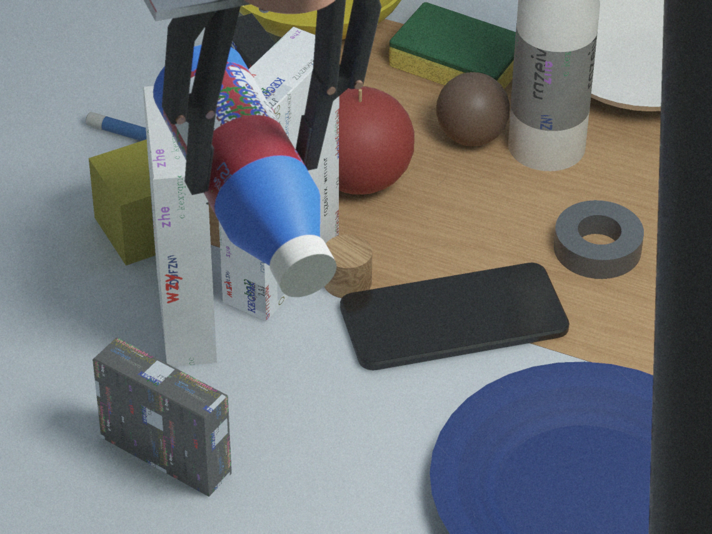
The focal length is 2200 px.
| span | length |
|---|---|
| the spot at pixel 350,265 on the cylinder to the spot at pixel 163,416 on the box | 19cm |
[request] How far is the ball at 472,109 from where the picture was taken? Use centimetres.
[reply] about 150.6cm
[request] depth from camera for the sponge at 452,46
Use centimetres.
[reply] about 158.6cm
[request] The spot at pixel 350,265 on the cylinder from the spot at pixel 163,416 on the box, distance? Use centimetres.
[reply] 19cm
